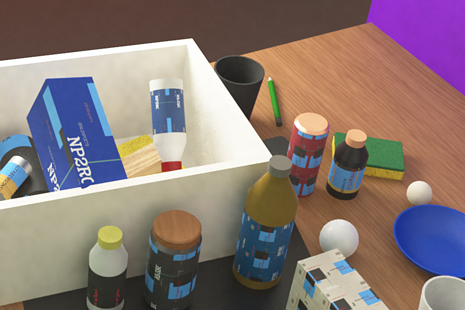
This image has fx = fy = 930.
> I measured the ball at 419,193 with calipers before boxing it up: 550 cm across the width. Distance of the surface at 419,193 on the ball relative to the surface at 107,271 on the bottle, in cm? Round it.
Around 54 cm.
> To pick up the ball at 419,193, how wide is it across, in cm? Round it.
That 550 cm doesn't fit this picture. I'd estimate 4 cm.
